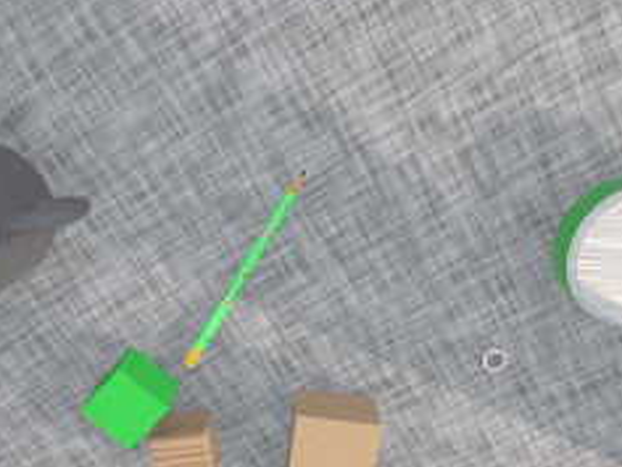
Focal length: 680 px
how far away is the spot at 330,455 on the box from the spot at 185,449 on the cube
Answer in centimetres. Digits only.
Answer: 9.4
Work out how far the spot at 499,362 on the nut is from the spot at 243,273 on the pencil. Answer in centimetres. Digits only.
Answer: 17.7
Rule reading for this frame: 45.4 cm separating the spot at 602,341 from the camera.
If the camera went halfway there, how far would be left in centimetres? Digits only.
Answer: 22.7
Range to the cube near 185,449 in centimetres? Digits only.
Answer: 42.1
